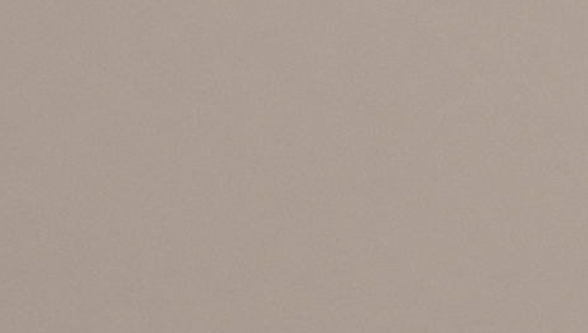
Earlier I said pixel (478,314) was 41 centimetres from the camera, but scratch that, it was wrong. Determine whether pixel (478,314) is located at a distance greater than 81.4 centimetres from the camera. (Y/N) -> N
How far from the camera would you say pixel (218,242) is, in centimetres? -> 47.2 centimetres
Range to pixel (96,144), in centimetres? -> 44.3 centimetres
